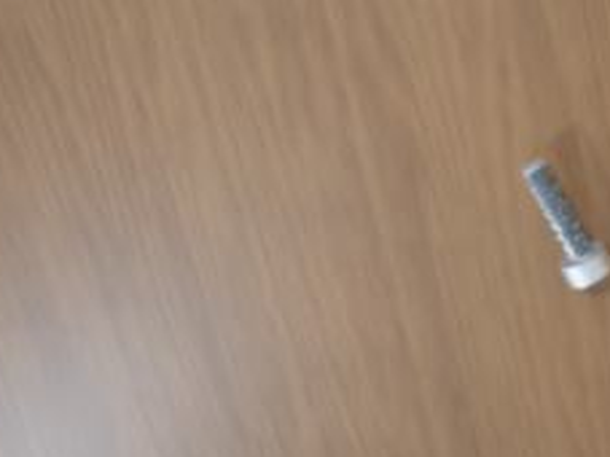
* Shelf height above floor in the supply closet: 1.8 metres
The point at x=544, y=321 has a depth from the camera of 0.231 metres.
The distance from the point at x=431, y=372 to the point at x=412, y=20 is 0.088 metres.
